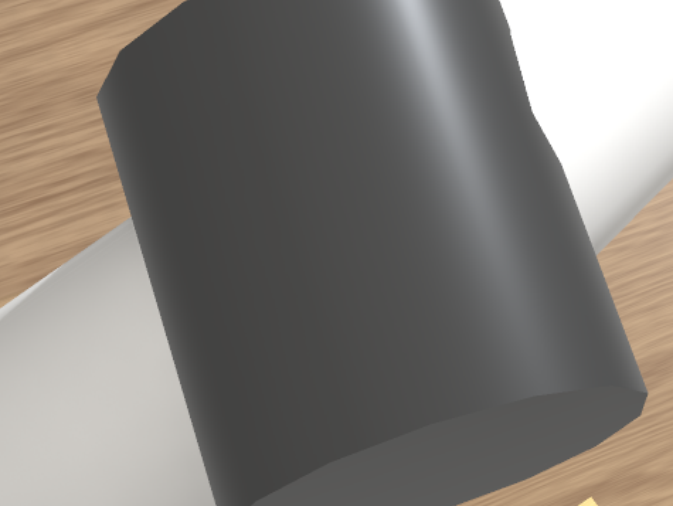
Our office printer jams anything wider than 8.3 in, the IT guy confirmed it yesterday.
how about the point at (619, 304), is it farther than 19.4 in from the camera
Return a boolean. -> True
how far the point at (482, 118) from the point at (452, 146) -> 0.5 in
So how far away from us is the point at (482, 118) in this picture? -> 16.1 in
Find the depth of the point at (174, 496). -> 17.9 in
